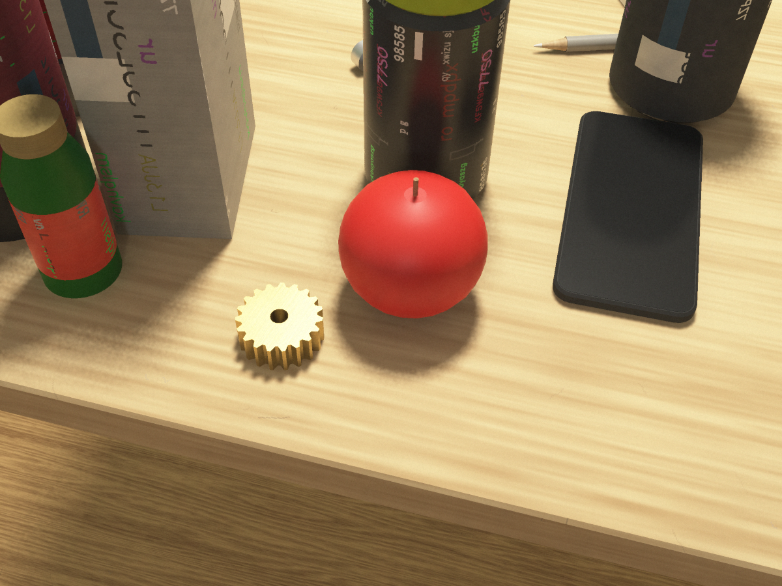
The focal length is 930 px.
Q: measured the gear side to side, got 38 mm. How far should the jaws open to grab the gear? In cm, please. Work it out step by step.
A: Real size: about 3.8 cm, as given
So the width is 3.8 cm.
